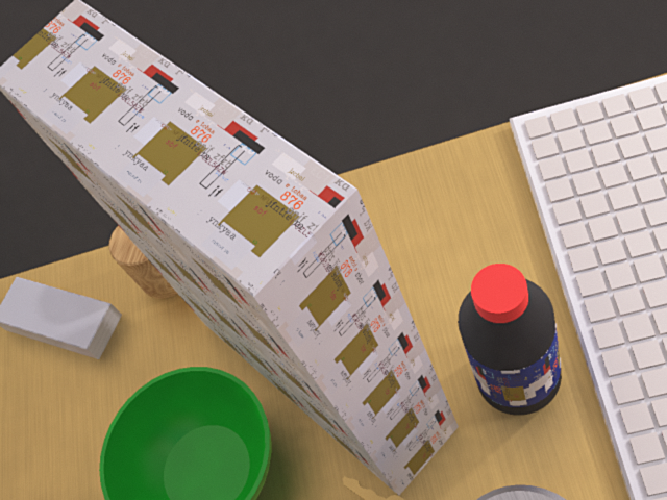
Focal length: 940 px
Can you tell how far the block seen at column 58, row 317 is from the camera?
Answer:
About 708 millimeters
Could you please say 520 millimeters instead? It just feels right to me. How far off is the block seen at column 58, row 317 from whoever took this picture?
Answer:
About 708 millimeters
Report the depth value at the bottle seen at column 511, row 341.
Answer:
About 522 millimeters
